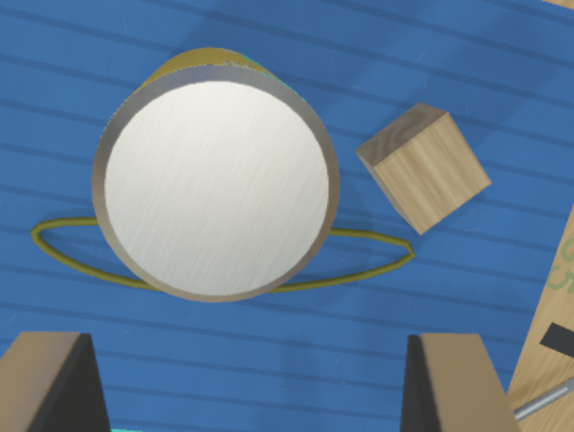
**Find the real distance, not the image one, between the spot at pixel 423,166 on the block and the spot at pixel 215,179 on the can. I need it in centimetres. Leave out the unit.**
12.2

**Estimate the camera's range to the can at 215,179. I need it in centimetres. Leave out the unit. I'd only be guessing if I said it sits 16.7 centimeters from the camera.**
16.3

